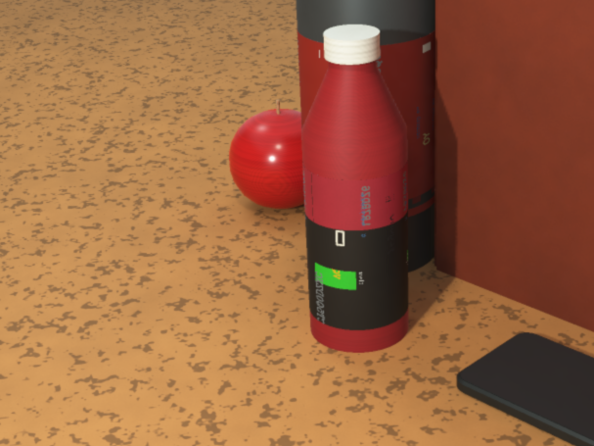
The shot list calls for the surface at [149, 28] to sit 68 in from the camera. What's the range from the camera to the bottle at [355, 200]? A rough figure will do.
25 in.
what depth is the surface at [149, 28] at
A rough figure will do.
52 in.
